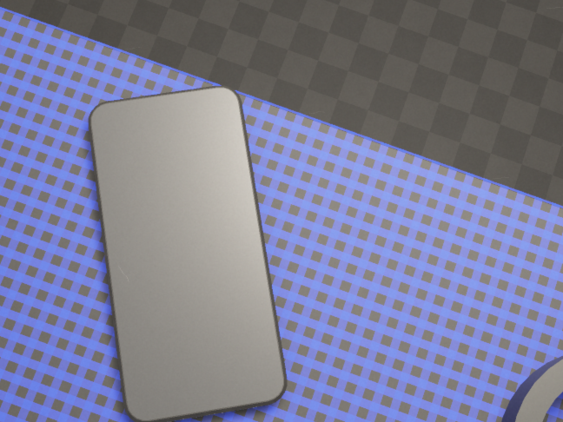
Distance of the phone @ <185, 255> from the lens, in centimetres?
46.1 cm
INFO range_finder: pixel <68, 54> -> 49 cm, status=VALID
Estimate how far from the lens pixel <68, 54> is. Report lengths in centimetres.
49 cm
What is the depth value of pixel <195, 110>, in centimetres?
47.7 cm
